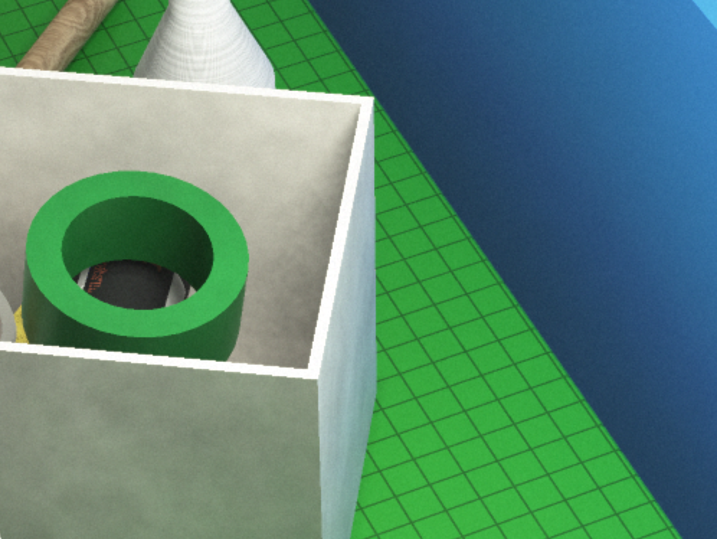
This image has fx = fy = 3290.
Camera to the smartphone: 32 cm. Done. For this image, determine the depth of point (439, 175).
218 cm
